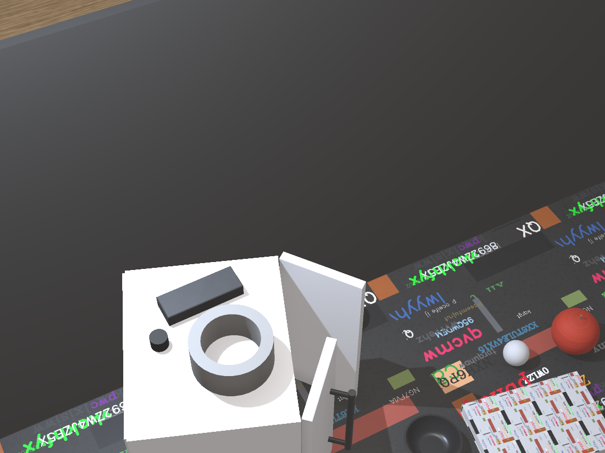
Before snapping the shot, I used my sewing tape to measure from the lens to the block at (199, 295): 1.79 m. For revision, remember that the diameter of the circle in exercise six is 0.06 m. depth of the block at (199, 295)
1.79 m
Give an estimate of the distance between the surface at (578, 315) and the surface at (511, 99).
0.94 m
